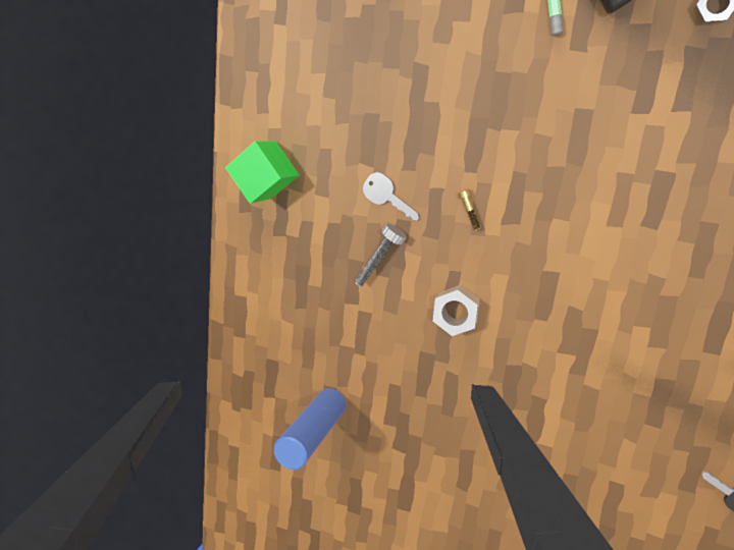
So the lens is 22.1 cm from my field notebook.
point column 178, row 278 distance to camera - 93.1 cm
